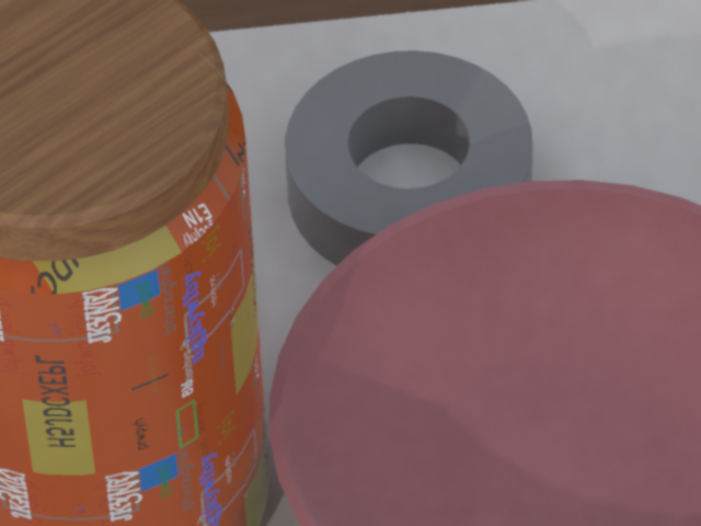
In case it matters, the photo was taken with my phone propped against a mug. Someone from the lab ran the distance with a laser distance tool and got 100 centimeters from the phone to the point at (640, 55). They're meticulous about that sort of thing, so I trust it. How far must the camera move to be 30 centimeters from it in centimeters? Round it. 70 centimeters
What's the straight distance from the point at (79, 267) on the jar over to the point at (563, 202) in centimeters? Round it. 18 centimeters
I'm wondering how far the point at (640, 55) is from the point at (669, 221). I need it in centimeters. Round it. 9 centimeters
